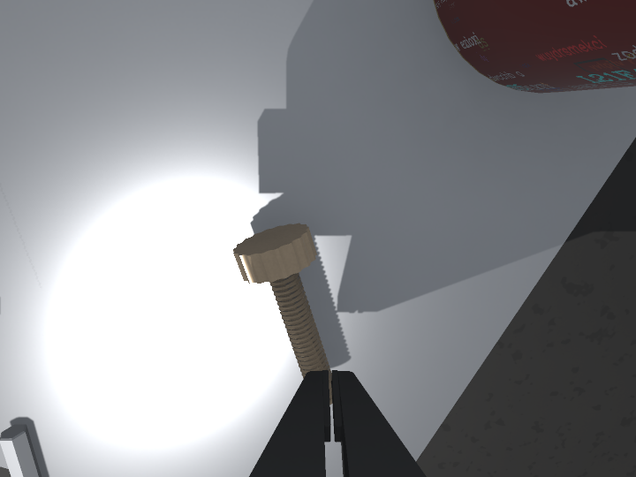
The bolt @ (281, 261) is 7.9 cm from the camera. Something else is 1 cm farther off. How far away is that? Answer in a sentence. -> That comes to 8.9 cm.
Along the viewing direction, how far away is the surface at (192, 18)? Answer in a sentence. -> It's 8 cm away.
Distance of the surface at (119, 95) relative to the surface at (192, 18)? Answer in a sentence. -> It comes to 2.3 cm.
